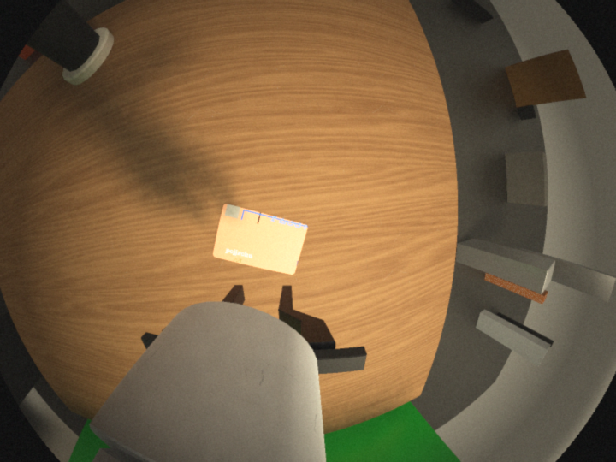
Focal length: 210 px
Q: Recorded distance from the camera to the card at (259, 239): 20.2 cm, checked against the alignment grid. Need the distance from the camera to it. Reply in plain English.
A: The distance between the lens and the card at (259, 239) is 20.2 cm.
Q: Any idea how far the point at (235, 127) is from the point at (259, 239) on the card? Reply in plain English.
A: The Euclidean distance from the point at (259, 239) on the card to the point at (235, 127) measures 11.4 cm.
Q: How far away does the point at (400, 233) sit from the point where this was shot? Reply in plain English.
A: The scene depth at the point at (400, 233) is 24 cm.
